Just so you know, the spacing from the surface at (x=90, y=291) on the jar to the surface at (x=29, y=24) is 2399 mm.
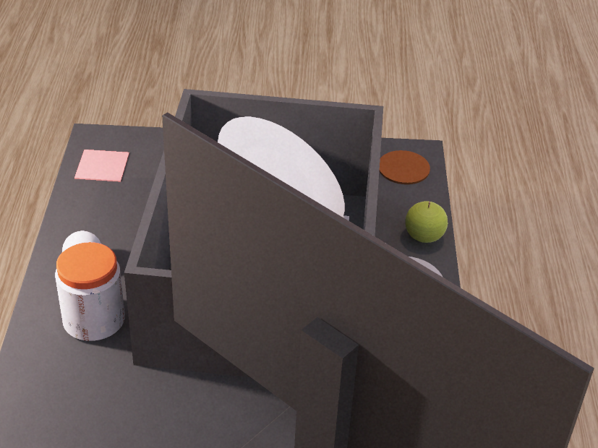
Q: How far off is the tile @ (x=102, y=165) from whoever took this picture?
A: It's 1689 mm away.
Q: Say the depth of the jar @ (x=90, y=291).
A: The depth is 1344 mm.
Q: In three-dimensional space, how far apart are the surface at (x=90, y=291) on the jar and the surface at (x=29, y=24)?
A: It's 2399 mm.
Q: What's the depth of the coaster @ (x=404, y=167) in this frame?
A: That's 1712 mm.
